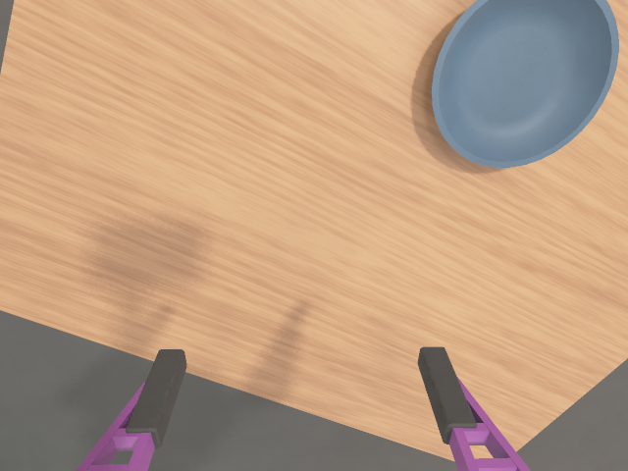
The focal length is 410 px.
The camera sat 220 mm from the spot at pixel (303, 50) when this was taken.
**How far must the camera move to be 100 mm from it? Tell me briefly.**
That comes to 120 mm.

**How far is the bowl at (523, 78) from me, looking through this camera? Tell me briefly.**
Depth: 227 mm.

